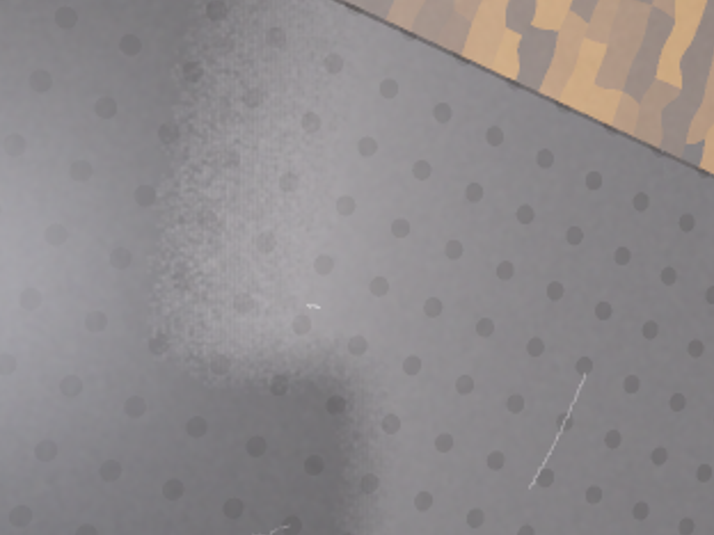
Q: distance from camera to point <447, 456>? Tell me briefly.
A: About 23.2 cm from the camera.
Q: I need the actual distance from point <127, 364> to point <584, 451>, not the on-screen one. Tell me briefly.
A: About 13 cm, straight-line.
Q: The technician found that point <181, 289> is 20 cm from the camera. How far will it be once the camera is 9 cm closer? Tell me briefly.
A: It works out to 11 cm.
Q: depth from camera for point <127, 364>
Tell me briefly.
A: 19.7 cm.
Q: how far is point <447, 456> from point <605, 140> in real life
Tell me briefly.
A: 9.5 cm
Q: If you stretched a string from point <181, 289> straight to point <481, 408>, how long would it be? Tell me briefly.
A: 8.6 cm
